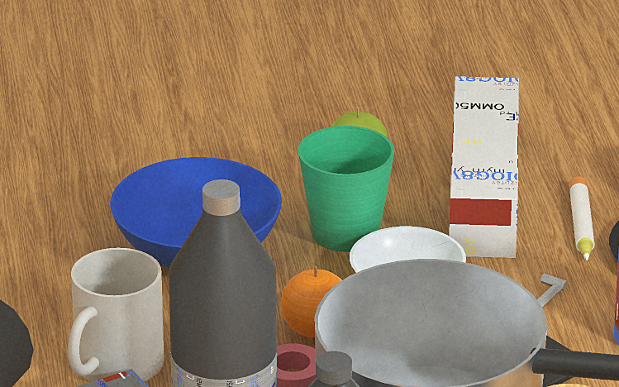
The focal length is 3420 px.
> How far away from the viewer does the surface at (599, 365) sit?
2.88 m
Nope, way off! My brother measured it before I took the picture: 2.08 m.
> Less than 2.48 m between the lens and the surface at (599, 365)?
yep
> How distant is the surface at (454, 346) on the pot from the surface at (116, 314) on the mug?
0.22 m
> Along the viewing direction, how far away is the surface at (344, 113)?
2.51 m
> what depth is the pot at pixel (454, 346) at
2.22 m
